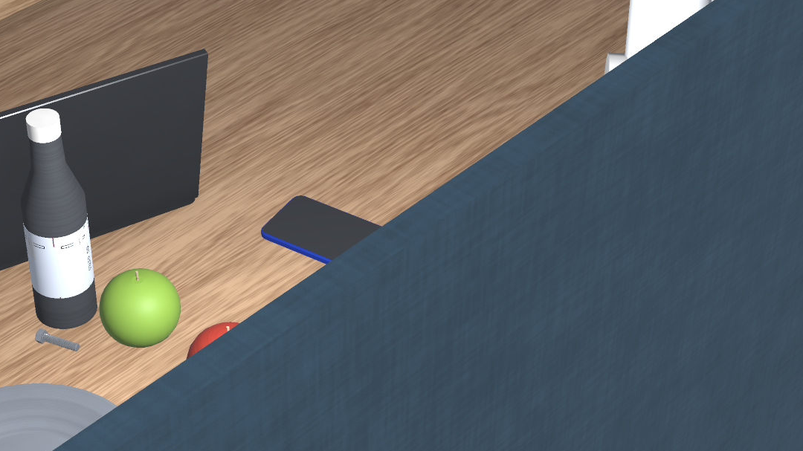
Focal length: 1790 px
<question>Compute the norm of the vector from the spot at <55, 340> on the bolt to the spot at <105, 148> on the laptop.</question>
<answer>approx. 0.19 metres</answer>
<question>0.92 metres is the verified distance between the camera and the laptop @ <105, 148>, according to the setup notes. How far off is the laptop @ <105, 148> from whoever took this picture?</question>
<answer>0.92 metres</answer>
